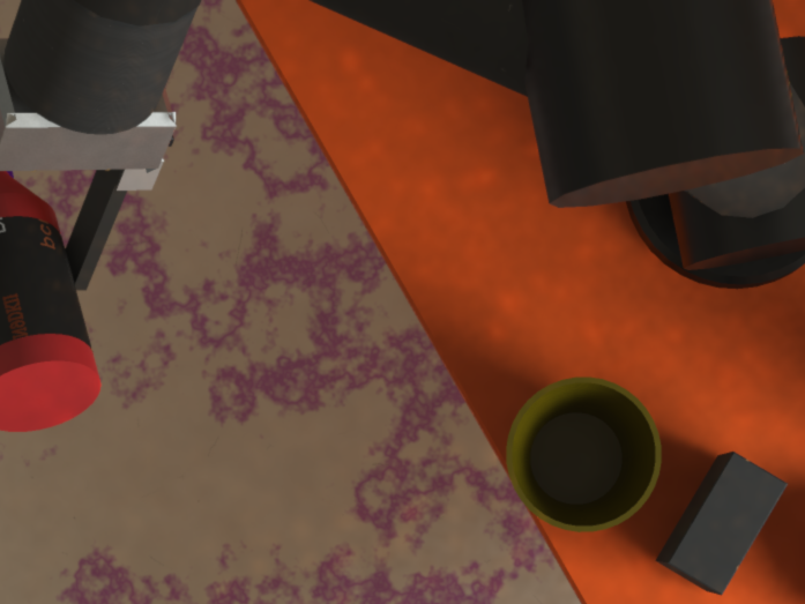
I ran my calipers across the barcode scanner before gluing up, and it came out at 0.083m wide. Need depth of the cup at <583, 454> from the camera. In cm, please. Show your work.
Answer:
Real span ≈ 8.1 cm
Opposite edges: (506, 454), (661, 454)
Span in pixels = 661 - 506 = 155 px
Focal length ≈ 2770 px
Depth = focal length * real span / span in pixels = 2770 * 8.1 / 155 = 144.8 cm
